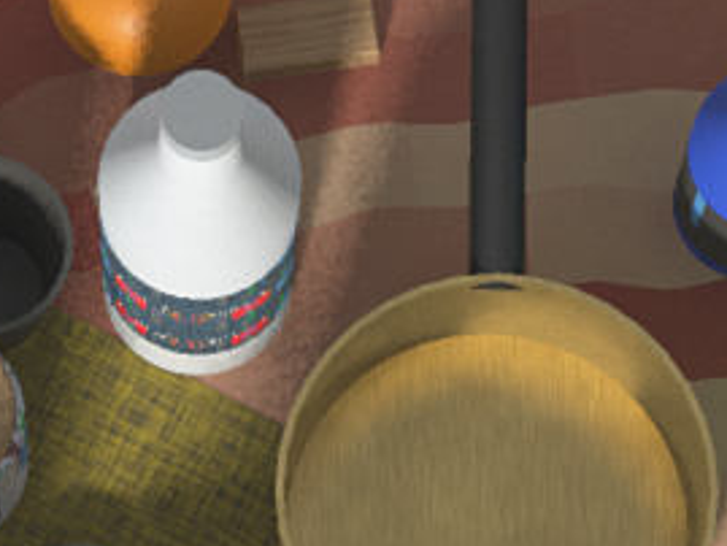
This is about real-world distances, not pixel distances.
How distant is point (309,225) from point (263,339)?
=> Around 0.06 meters, point to point.
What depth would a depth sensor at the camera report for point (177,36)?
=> Maybe 2.97 meters.
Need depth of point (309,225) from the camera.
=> It's about 3.01 meters away.
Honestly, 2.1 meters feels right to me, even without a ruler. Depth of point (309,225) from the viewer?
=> Estimated at 3.01 meters.
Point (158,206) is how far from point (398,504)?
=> That's roughly 0.25 meters.
